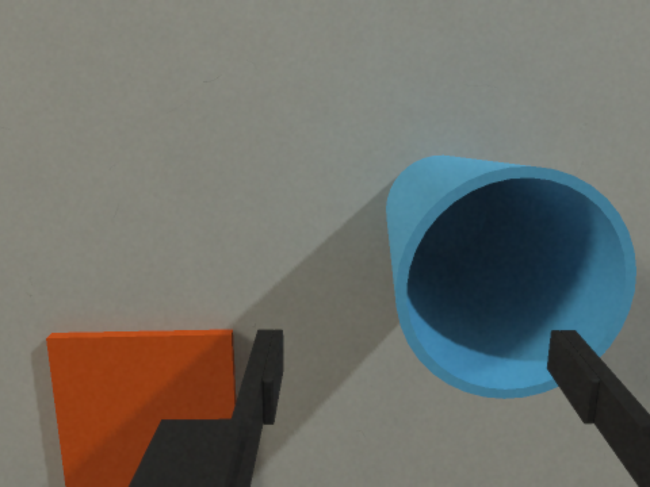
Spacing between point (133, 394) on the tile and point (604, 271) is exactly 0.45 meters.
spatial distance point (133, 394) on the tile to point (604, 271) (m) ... 0.45
